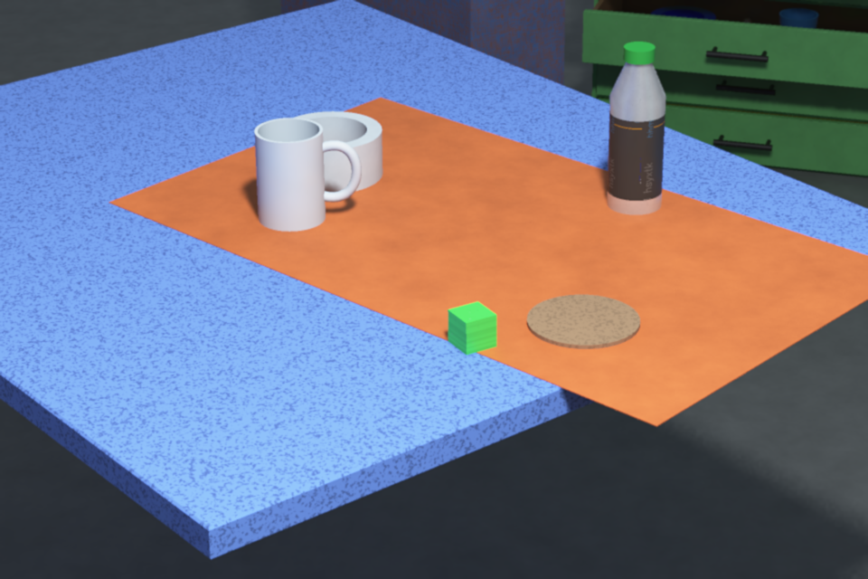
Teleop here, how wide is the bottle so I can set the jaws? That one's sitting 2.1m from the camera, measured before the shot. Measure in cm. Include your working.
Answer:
Distance from the camera = 210.0 cm, as given
Opposite edges: (609, 127), (664, 129)
Size in pixels = √((664 - 609)² + (129 - 127)²) = 55 px
Focal length ≈ 2200 px
Real size = distance from the camera × size in pixels / focal length = 210.0 × 55 / 2200 = 5.2 cm
